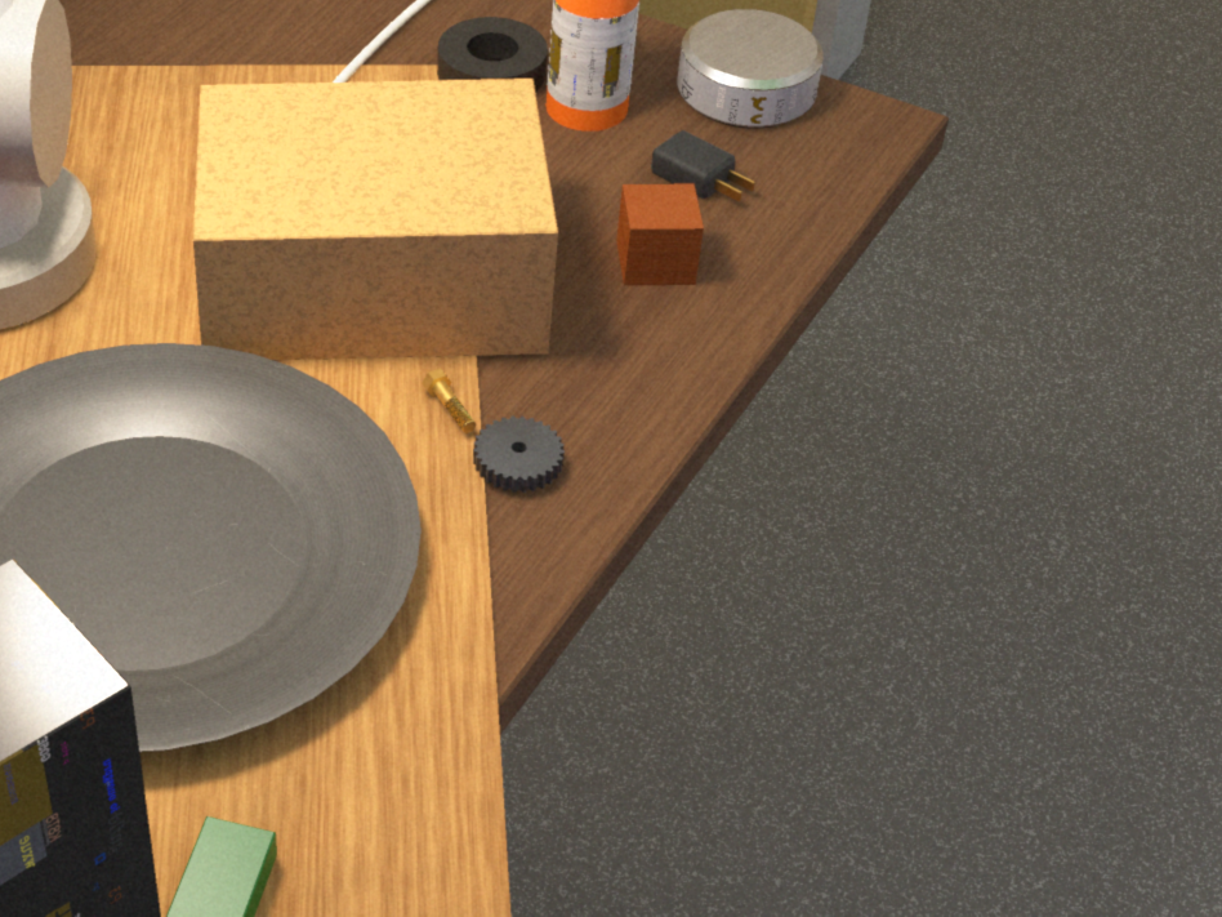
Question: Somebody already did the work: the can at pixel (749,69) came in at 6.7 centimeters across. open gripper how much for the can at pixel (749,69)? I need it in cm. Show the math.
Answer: True size = 6.7 cm, as given
There's nothing to calculate: the width is 6.7 cm.
